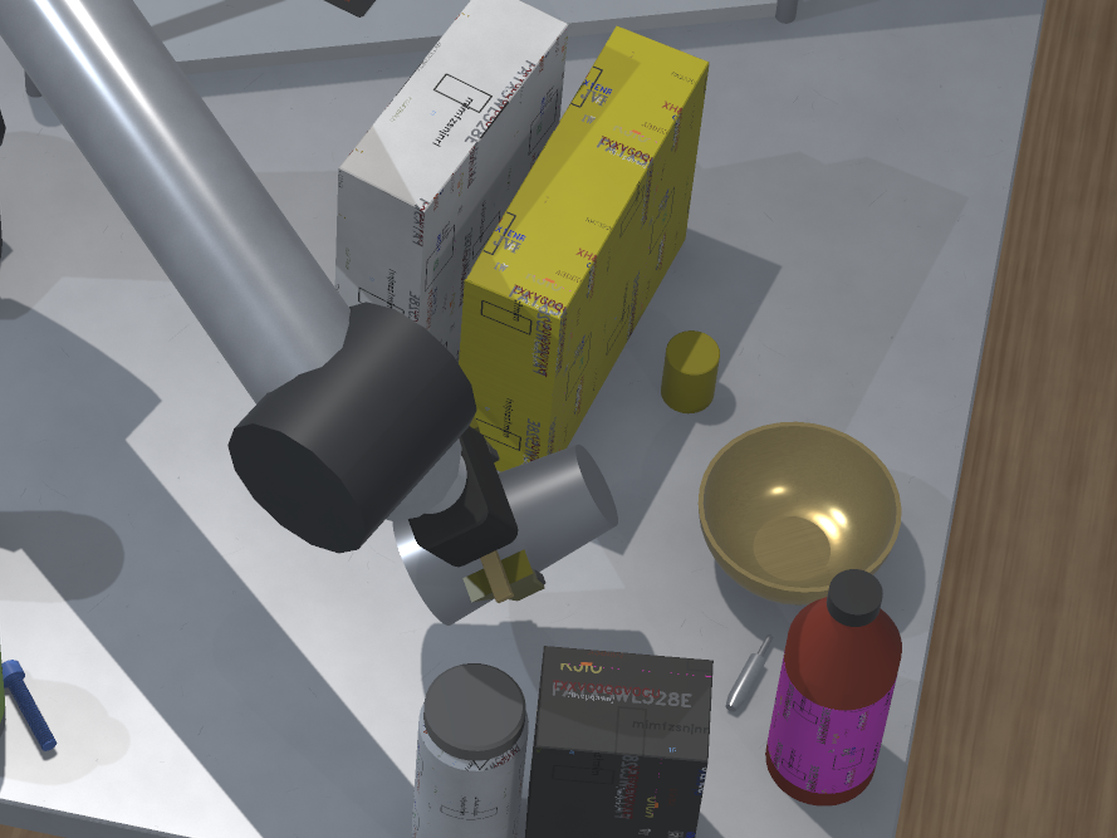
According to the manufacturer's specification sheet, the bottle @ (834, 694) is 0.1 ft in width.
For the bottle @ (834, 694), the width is 0.1 ft.
